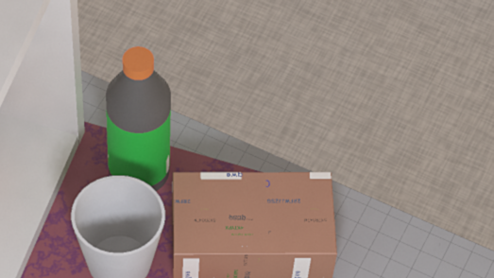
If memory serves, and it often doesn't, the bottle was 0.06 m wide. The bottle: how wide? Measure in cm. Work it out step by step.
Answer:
Depth ~ 163.8 cm
Edge pixels: (107, 118), (170, 118)
Size in pixels = 170 - 107 = 63 px
Focal length ~ 1670 px
True size = depth * size in pixels / focal length = 163.8 * 63 / 1670 = 6.2 cm
